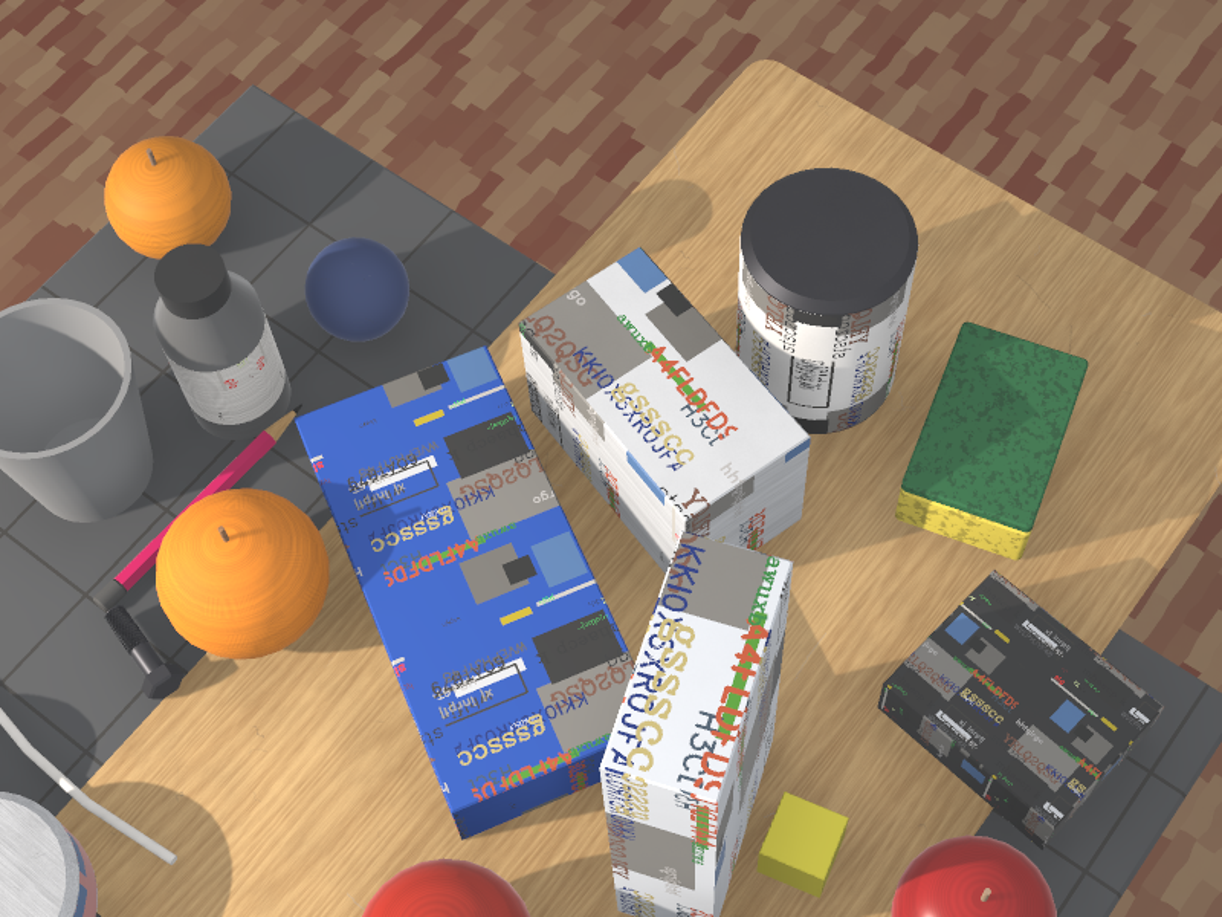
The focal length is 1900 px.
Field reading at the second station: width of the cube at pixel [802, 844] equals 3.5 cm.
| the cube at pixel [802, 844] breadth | 3.5 cm. |
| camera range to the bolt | 104 cm. |
